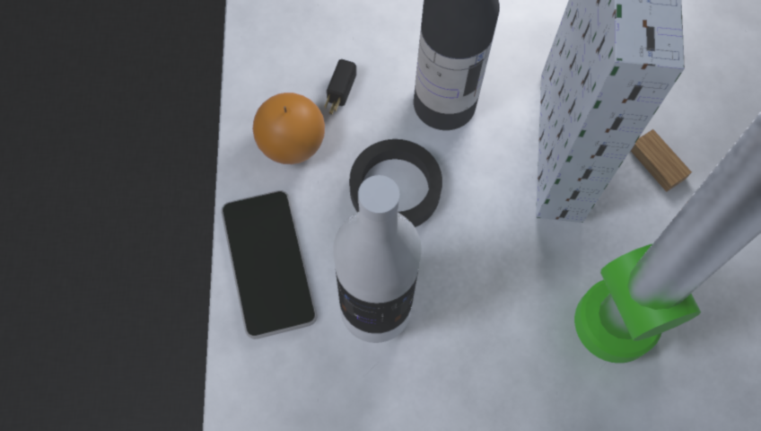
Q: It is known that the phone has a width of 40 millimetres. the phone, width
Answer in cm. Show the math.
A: True span ≈ 4.0 cm (as stated)
No estimate is needed, so the answer is 4.0 cm.
